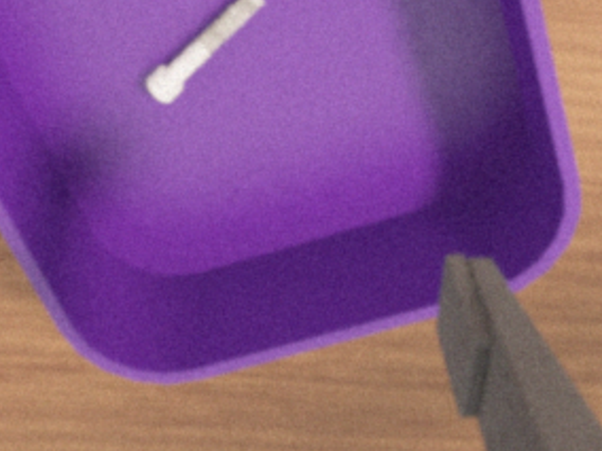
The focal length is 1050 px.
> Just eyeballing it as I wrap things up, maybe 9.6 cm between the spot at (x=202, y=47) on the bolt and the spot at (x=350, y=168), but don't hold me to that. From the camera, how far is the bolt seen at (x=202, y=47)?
About 20.1 cm
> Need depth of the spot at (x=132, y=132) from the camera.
About 21.6 cm
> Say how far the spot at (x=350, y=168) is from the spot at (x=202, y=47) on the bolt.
About 4.4 cm
